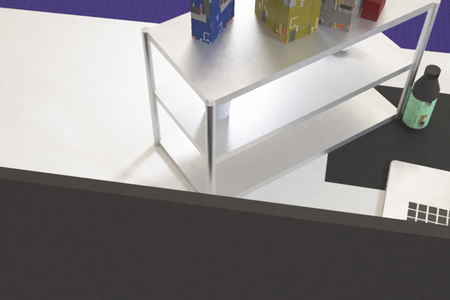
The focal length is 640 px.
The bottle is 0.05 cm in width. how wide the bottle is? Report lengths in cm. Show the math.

0.05 cm can't be right, so I'll go by the picture.
Distance ≈ 130.7 cm
Endpoints: (410, 94), (435, 103)
Apparent size = sqrt((435 - 410)^2 + (103 - 94)^2) = 27 px
Physical size = distance * apparent size / focal length = 130.7 * 27 / 640 = 5.5 cm
